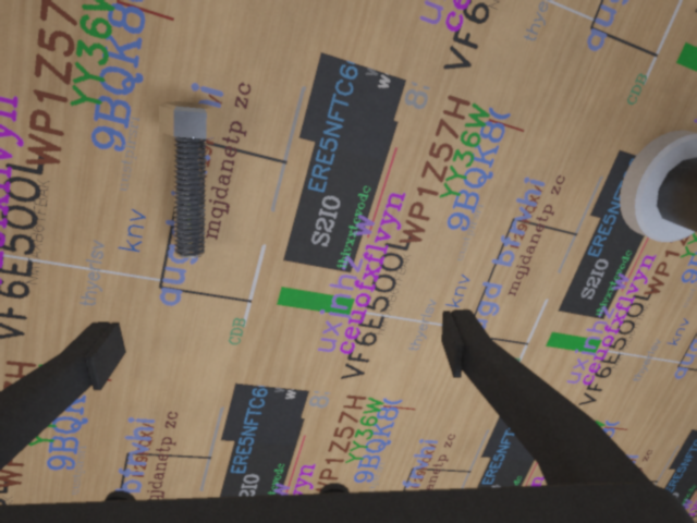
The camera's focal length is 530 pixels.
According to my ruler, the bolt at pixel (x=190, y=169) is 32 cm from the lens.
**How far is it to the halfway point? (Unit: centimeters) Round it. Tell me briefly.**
That would be 16 cm.

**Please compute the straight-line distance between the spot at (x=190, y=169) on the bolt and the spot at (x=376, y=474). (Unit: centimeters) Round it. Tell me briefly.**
It comes to 33 cm.

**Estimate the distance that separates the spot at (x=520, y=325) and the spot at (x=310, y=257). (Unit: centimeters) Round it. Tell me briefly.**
It comes to 20 cm.

